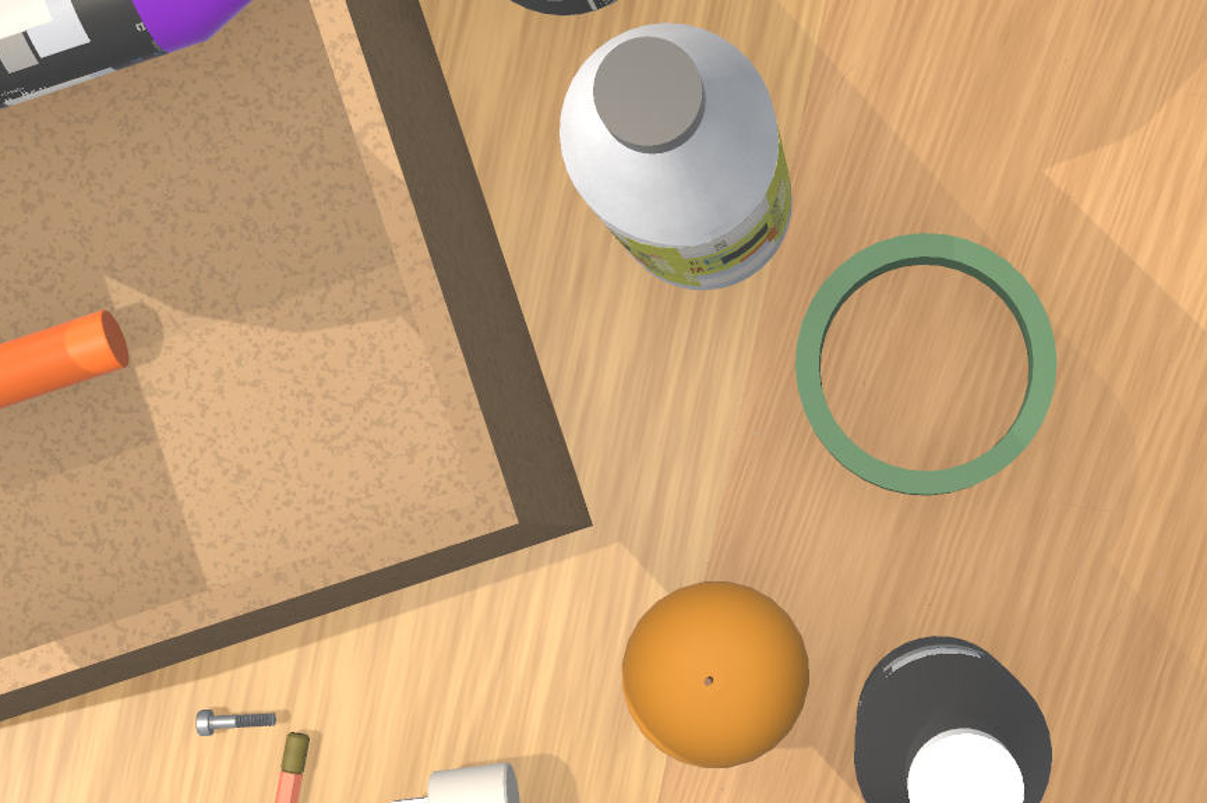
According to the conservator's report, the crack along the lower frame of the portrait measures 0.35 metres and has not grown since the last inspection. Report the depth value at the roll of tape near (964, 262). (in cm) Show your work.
Real size ≈ 9.2 cm
Edge pixels: (810, 421), (1042, 306)
Apparent size = √((1042 - 810)² + (421 - 306)²) = 259 px
Focal length ≈ 2200 px
Depth = focal length × real size / apparent size = 2200 × 9.2 / 259 = 78.1 cm
